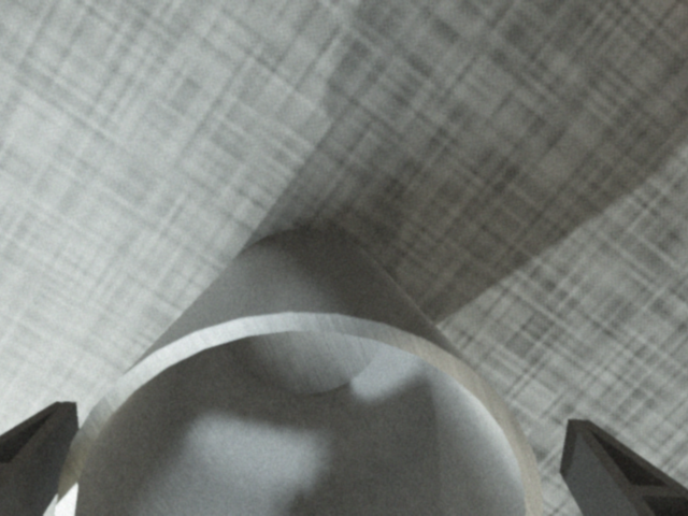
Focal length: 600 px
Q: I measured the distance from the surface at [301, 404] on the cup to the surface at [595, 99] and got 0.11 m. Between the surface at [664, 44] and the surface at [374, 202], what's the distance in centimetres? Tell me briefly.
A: Straight line: 8 centimetres.
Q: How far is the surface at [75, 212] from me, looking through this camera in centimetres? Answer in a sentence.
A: It's 15.3 centimetres away.
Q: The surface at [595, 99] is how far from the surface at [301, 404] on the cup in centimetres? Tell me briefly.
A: Straight line: 11 centimetres.
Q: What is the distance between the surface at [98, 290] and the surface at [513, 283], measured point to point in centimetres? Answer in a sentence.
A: It comes to 11.3 centimetres.
